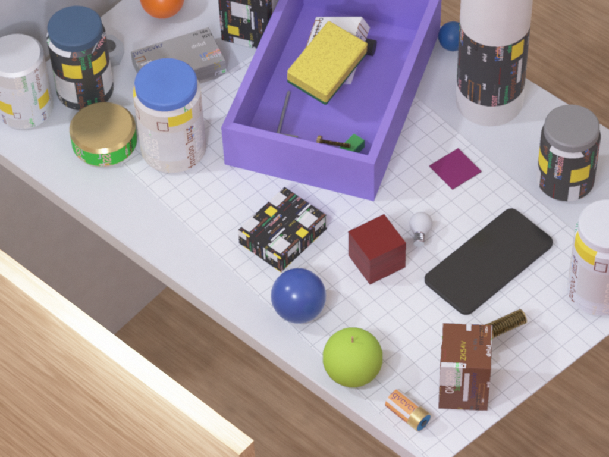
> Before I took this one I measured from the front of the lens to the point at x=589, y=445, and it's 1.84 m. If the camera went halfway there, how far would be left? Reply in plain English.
Going by the figure you gave, it's 0.92 m.
